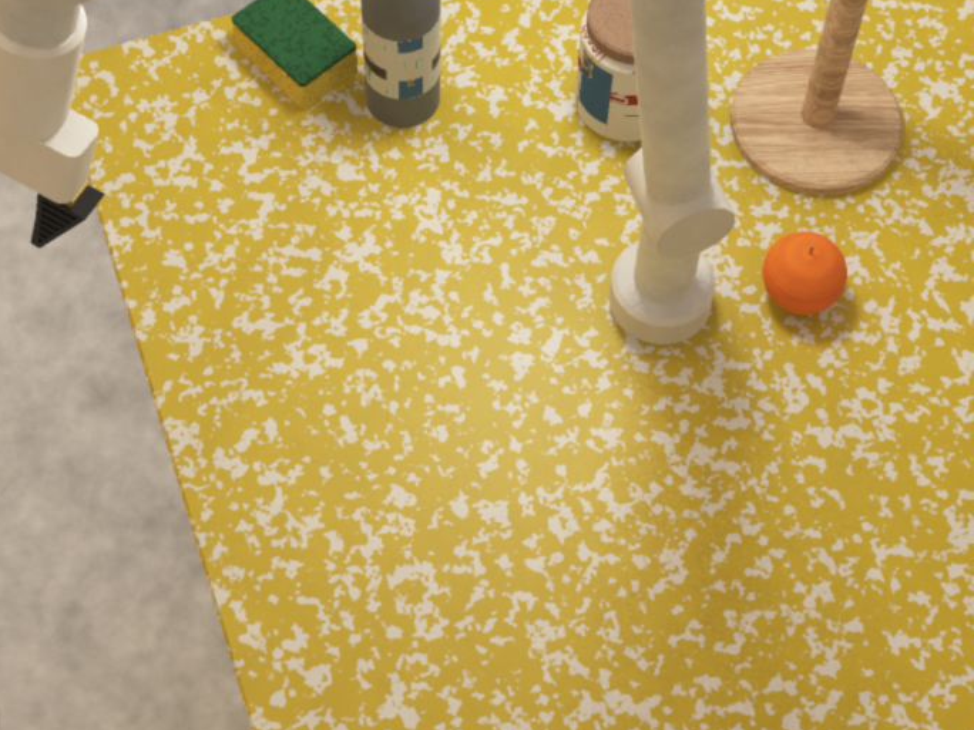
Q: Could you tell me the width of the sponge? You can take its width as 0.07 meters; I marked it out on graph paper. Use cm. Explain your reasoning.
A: Real span ≈ 7.0 cm (given)
No estimate is needed, so the answer is 7.0 cm.
